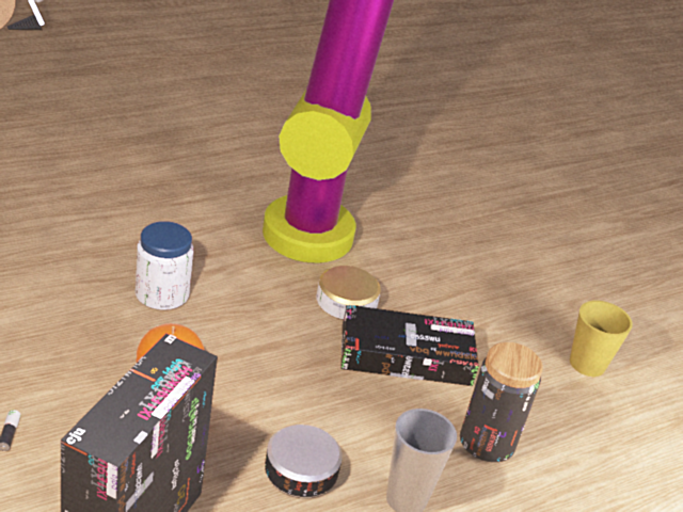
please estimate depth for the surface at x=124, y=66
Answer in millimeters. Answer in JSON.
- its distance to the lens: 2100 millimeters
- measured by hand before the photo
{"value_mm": 2100}
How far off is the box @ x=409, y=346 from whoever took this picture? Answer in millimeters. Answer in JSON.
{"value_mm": 1498}
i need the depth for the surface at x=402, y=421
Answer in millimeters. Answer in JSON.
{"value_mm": 1276}
